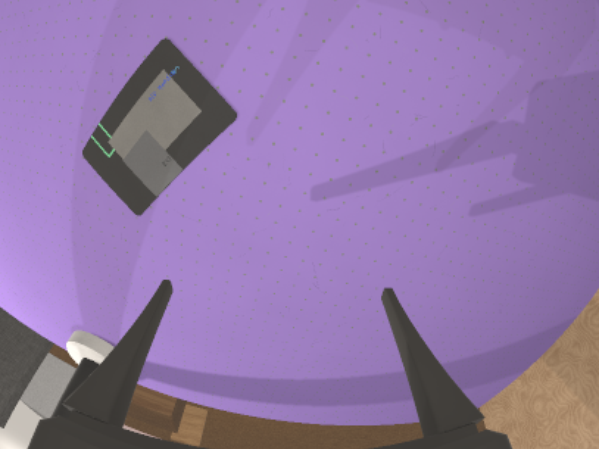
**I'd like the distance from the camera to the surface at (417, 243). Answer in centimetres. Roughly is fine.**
That's 15cm.

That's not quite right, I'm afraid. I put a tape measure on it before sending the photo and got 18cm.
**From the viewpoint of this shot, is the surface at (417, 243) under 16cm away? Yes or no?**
No

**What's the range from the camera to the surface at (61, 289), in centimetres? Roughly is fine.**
The depth is 23cm.

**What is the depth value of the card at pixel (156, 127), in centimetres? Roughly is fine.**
14cm from the camera.

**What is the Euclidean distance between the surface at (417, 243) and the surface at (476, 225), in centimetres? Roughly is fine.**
I get 5cm.

